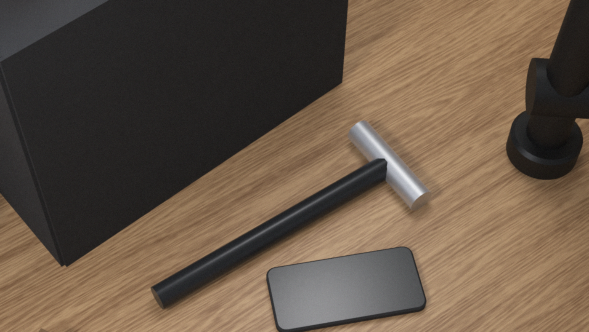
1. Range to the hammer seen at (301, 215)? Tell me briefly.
Its depth is about 1.085 metres.
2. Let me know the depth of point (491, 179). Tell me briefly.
1.142 metres from the camera.
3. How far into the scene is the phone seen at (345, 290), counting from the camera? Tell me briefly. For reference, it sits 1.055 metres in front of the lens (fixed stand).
The depth is 1.055 metres.
